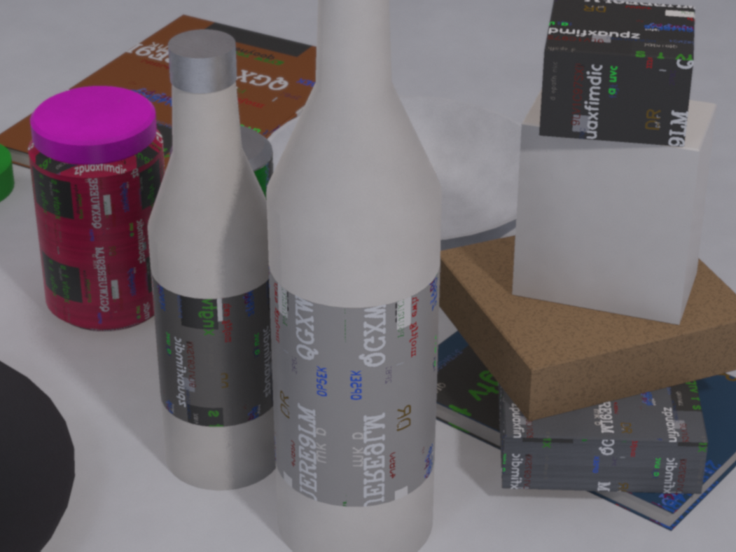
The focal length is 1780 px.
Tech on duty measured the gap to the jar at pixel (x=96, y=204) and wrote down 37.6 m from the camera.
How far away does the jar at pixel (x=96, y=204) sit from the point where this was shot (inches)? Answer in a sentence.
Roughly 37.6 inches. The 37.6 m figure must have the wrong number or unit.
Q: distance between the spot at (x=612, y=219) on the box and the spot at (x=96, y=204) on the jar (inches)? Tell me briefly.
Straight line: 11.1 inches.
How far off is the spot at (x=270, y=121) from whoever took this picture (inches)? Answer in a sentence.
It's about 47.1 inches away.
